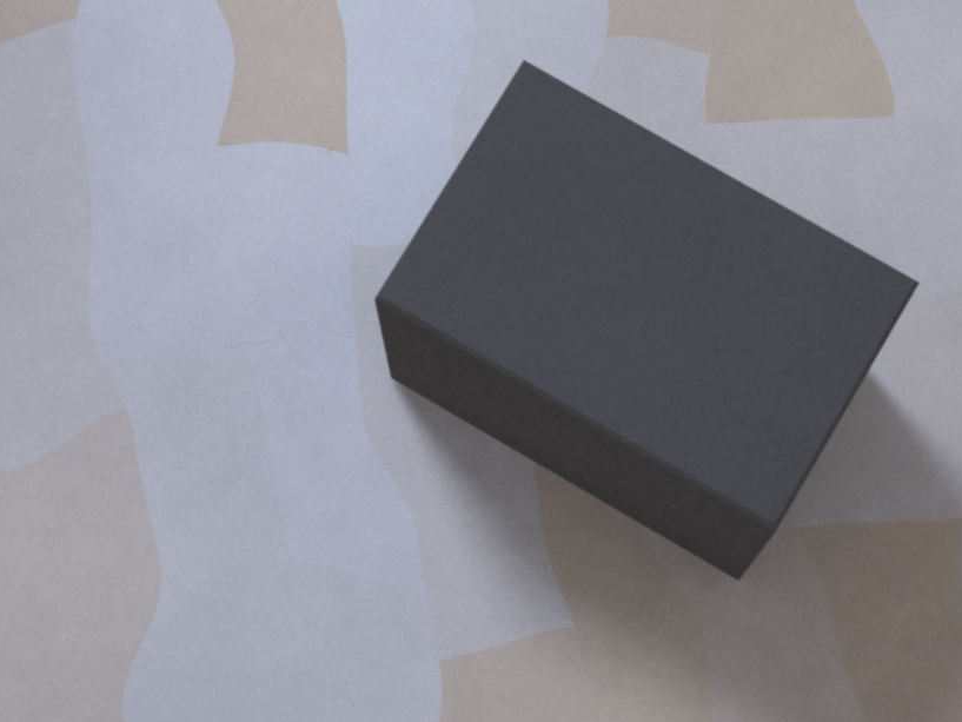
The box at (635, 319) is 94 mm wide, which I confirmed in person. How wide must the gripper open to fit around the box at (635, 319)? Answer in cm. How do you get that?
Actual size ≈ 9.4 cm (given)
There's nothing to calculate: the width is 9.4 cm.
